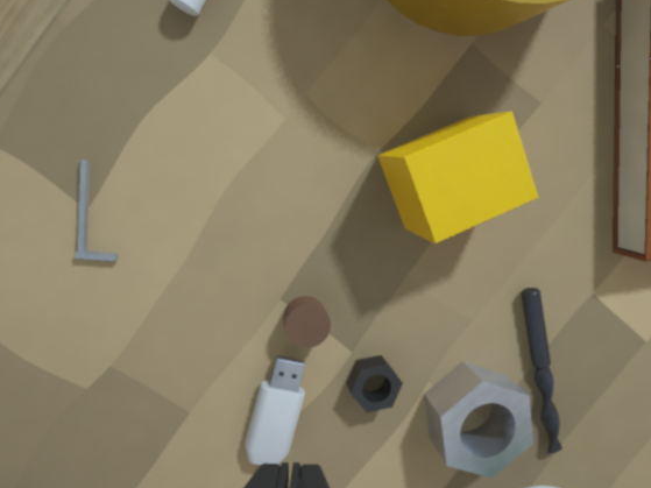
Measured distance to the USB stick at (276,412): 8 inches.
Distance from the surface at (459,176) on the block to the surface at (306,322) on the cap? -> Around 3 inches
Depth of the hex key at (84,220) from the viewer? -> Around 7 inches
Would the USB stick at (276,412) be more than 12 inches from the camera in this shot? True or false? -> False
